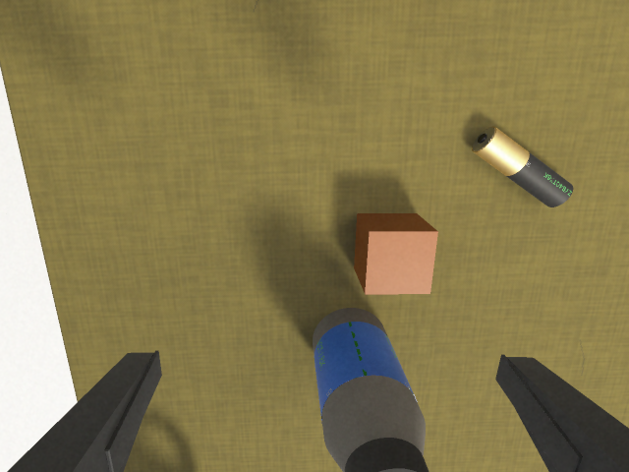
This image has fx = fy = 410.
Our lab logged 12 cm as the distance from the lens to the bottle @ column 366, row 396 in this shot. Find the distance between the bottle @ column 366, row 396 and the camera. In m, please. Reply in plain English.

It's 0.12 m.

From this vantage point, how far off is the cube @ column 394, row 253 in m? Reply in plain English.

The camera is 0.138 m from the cube @ column 394, row 253.

